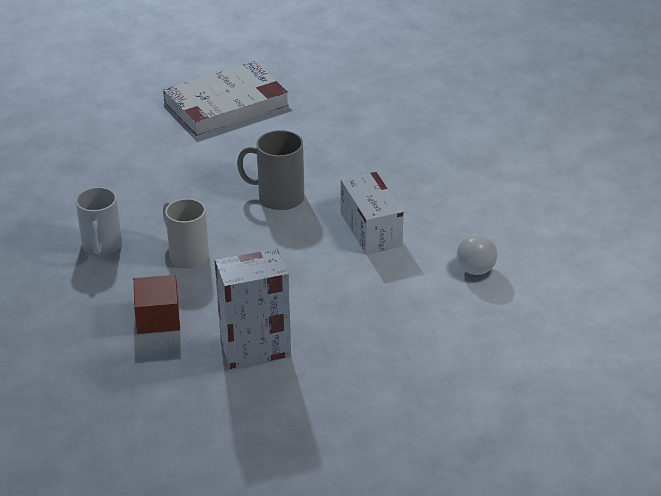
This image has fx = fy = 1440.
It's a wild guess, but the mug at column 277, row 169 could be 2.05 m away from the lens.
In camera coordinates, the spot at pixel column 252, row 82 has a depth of 2.77 m.
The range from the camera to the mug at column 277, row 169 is 2.44 m.
